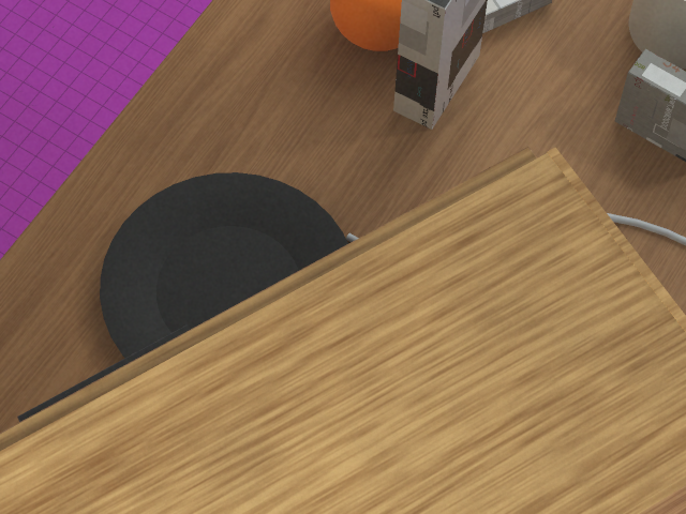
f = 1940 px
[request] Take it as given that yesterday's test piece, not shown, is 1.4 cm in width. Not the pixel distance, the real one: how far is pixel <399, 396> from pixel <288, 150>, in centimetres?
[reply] 64.9
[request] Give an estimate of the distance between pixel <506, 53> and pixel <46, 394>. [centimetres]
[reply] 47.6
